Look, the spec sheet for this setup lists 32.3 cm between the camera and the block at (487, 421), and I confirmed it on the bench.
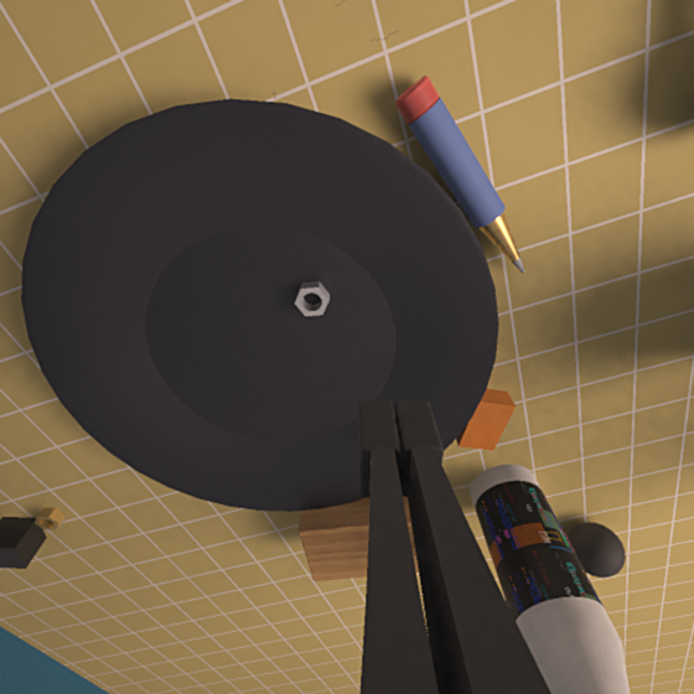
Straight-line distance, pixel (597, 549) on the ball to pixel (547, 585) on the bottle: 14.5 cm.
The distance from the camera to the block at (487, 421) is 32.3 cm.
